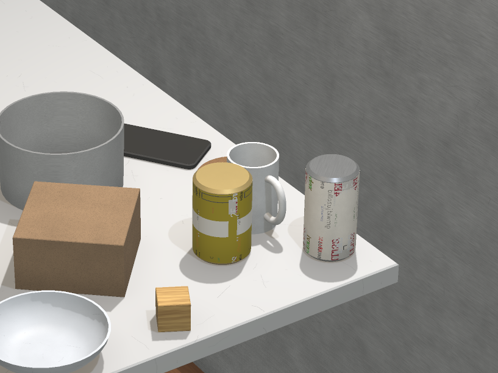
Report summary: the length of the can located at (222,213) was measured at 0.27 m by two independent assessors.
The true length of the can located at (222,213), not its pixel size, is 0.27 m.
